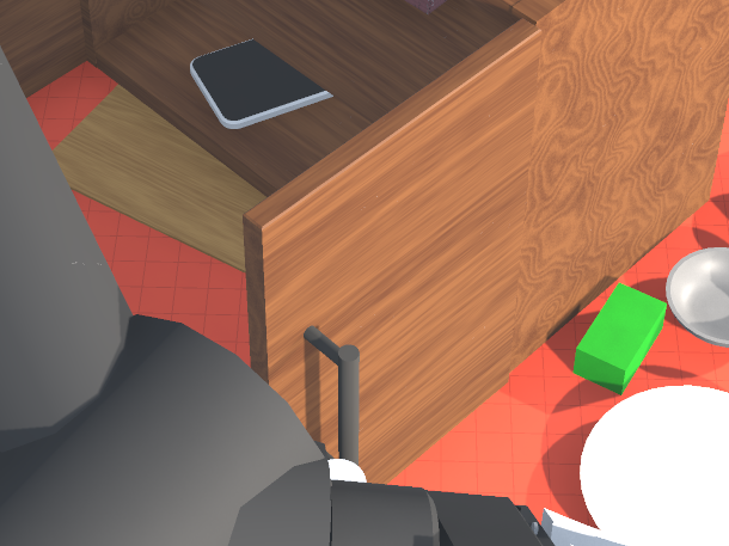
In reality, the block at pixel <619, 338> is 0.04 m wide.
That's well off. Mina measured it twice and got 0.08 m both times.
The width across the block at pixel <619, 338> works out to 0.08 m.
